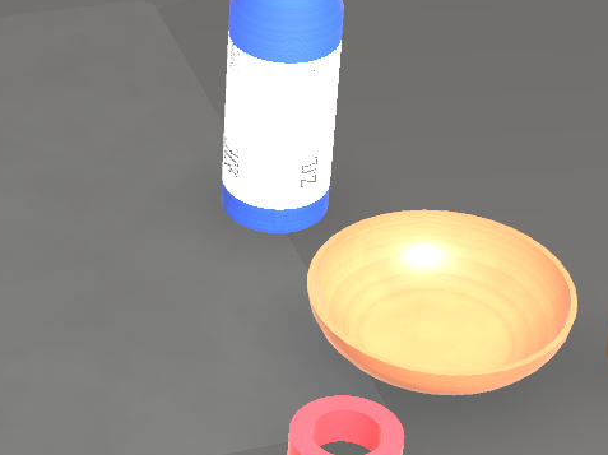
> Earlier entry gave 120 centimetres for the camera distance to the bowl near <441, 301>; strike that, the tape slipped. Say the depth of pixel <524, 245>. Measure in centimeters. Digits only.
103.1
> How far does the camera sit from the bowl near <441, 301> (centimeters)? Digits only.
103.6
